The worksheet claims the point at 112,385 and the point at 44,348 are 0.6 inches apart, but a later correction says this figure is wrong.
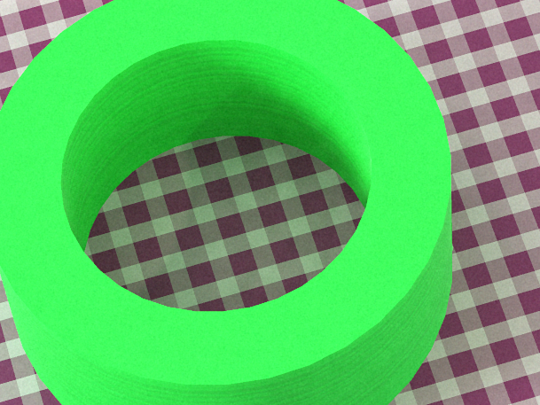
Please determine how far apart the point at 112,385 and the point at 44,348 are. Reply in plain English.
Approximately 0.9 inches.

